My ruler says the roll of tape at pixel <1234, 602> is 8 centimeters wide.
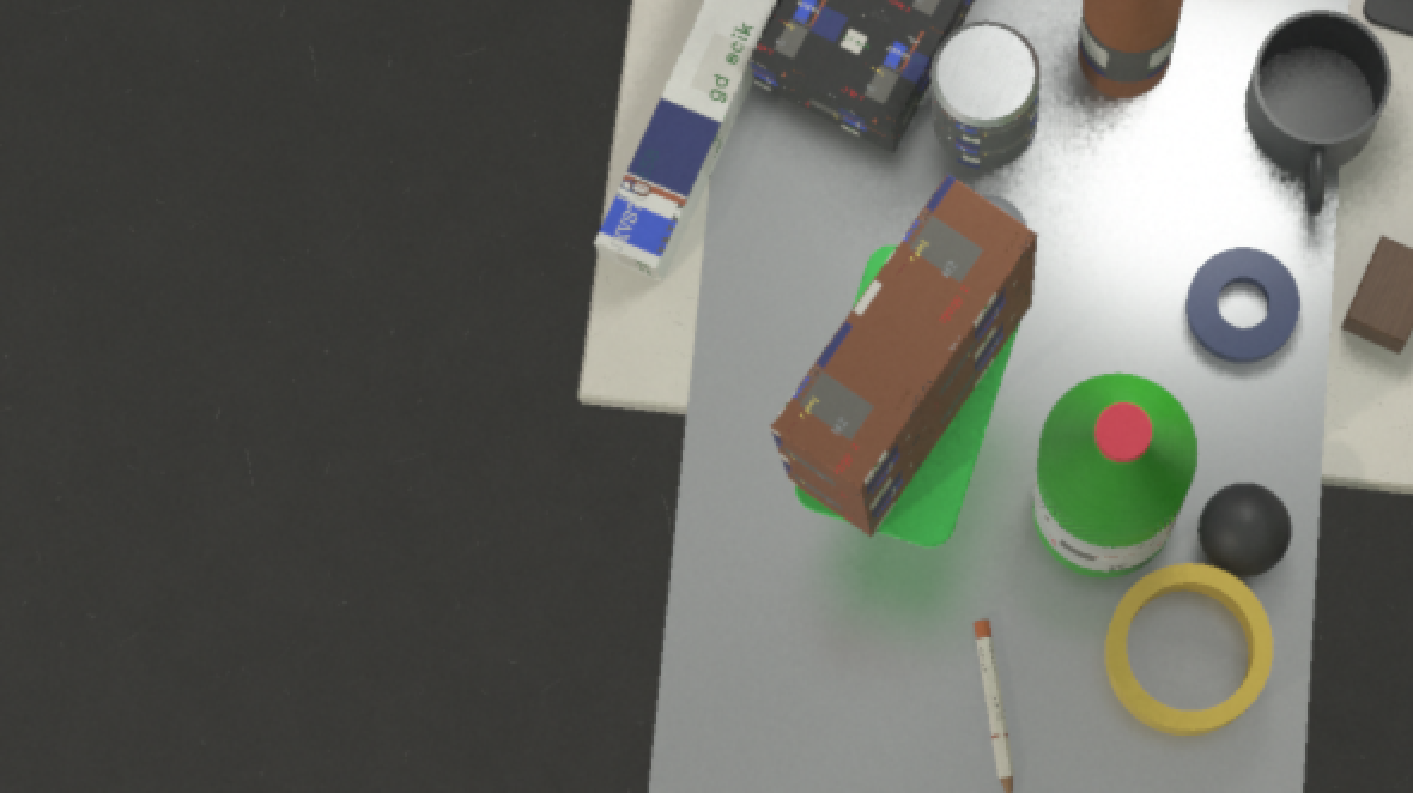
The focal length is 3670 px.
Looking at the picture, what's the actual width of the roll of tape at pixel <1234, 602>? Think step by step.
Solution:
Physical size = 8.0 cm (your figure)
There's nothing to calculate: the width is 8.0 cm.
